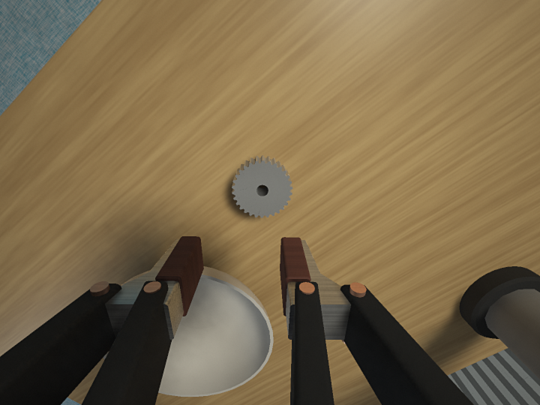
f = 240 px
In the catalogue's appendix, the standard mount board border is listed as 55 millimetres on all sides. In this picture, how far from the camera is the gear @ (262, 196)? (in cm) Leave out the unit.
20.1

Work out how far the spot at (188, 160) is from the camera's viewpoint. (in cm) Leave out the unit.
20.8

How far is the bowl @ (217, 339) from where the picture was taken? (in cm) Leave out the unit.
28

